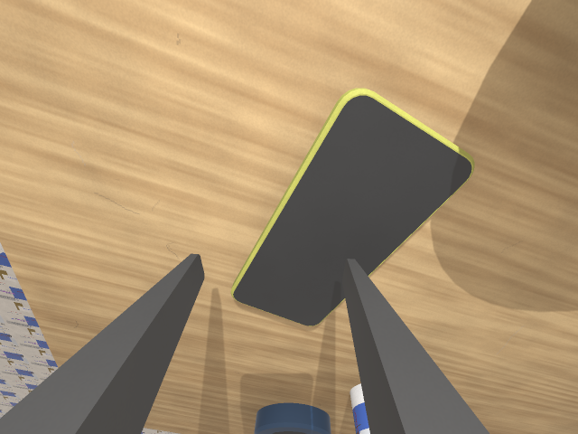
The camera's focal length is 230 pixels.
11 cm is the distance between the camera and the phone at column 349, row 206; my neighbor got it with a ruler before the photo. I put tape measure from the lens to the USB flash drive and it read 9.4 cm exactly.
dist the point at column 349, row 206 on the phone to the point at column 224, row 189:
6.3 cm
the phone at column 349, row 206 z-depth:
11 cm
